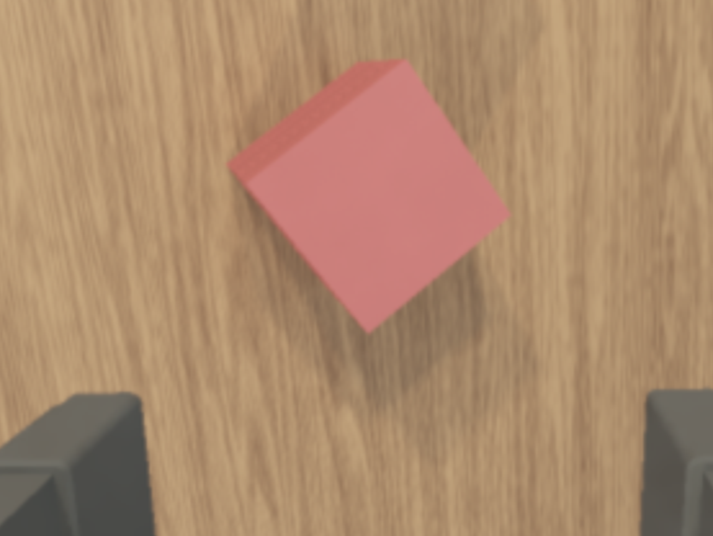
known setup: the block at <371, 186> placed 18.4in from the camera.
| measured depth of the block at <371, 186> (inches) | 18.4 |
